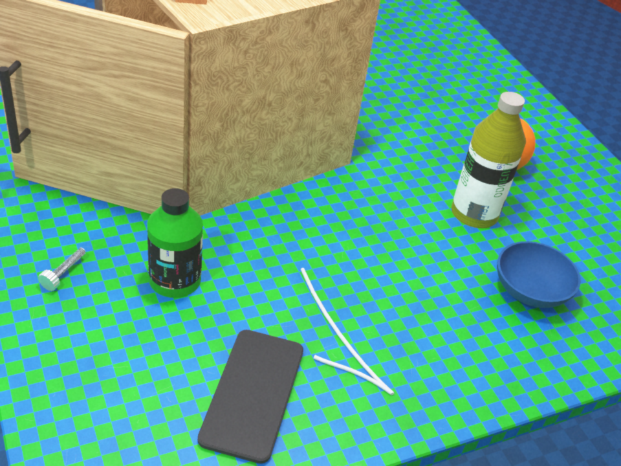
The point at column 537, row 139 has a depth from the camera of 130.4 cm.
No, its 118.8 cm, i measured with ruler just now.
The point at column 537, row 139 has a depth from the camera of 118.8 cm.
